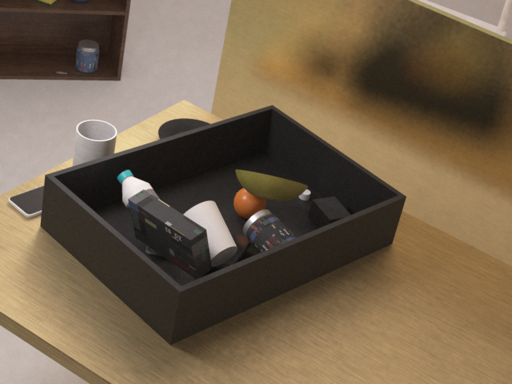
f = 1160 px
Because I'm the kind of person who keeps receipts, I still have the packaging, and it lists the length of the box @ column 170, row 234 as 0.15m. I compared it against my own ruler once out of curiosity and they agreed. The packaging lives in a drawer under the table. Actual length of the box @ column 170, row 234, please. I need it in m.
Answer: 0.15m
